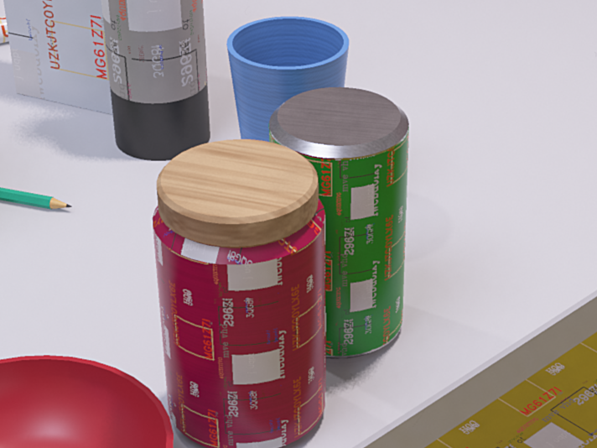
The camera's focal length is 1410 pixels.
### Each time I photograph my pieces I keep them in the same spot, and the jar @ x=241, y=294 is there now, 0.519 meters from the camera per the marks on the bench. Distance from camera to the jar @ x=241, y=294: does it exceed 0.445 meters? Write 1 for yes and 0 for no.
1

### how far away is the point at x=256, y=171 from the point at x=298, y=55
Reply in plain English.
A string stretched from the point at x=298, y=55 to the point at x=256, y=171 would measure 0.187 meters.

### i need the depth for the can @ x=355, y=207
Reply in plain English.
Along the camera's viewing axis, the can @ x=355, y=207 is 0.574 meters out.

